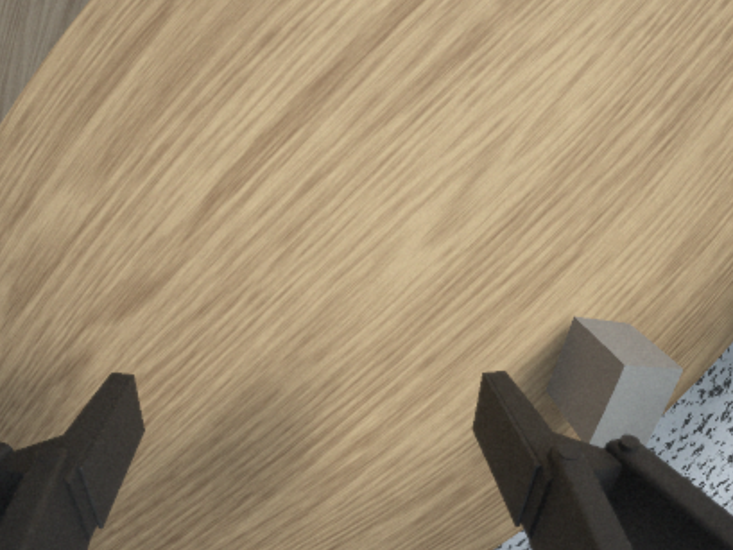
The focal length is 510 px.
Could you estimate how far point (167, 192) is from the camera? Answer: Approximately 17.1 cm.
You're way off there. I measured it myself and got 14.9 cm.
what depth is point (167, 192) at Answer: 14.9 cm, as you mentioned.
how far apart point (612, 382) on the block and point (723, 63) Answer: I get 13 cm.
